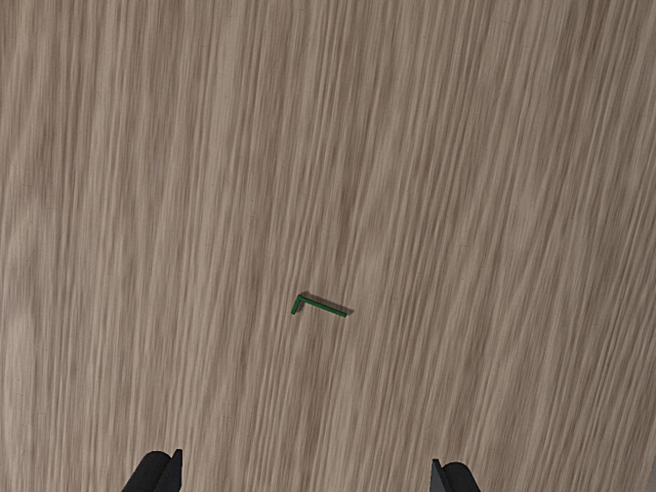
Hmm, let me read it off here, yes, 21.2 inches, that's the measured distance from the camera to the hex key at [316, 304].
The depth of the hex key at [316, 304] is 21.2 inches.
